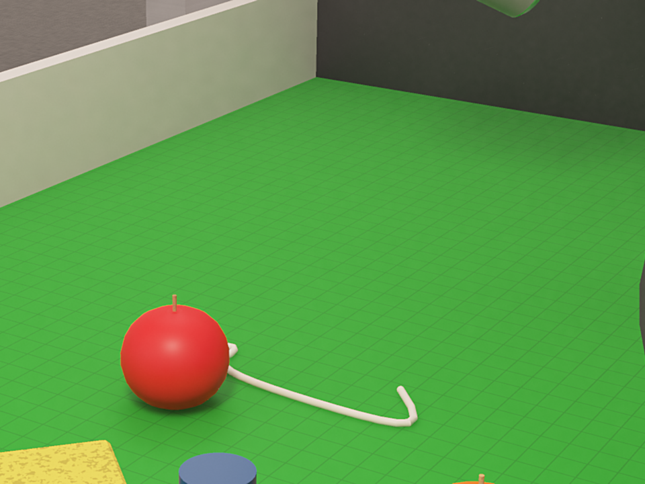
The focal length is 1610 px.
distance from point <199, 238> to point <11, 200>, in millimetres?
around 183 millimeters
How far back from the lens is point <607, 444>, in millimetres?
around 964 millimeters
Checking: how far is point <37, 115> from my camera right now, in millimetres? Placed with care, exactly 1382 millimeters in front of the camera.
1382 millimeters
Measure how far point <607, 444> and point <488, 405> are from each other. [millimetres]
around 83 millimeters
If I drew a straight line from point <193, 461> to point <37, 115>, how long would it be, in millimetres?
around 797 millimeters
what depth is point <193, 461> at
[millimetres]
around 635 millimeters
